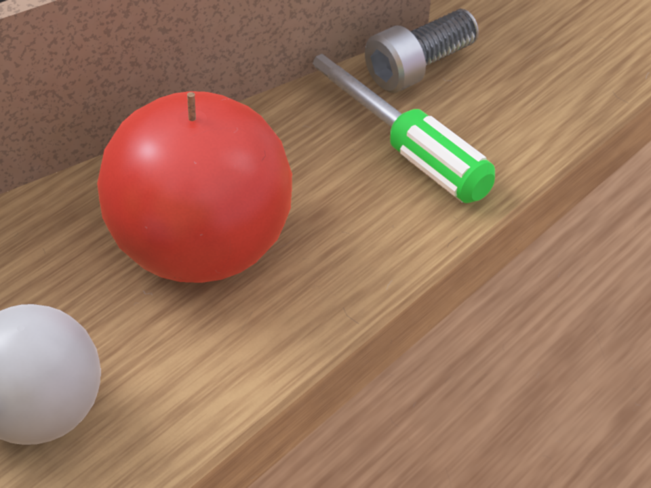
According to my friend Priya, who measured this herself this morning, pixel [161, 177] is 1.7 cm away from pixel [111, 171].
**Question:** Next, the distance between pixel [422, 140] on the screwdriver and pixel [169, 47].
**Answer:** A straight line from pixel [422, 140] on the screwdriver to pixel [169, 47] would be 8 cm long.

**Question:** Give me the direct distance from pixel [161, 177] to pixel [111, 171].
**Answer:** The 3D distance between pixel [161, 177] and pixel [111, 171] comes to 1.7 cm.

